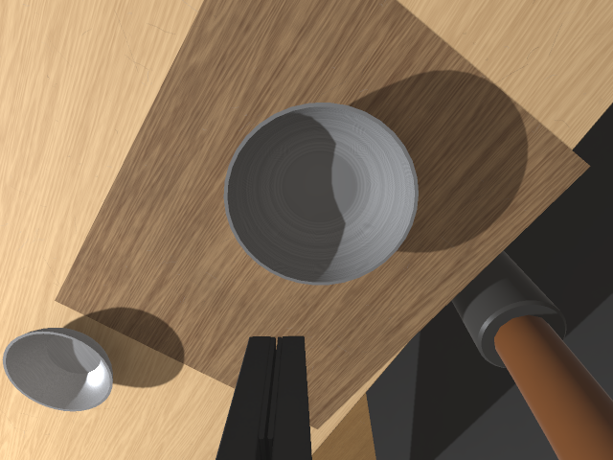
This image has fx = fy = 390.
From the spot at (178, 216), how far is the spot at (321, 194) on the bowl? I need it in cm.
13.8 cm
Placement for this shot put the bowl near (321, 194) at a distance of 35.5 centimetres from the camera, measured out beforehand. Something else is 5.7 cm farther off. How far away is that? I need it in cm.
41.2 cm
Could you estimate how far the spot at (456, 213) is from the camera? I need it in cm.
36.6 cm
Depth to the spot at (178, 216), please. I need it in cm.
37.1 cm
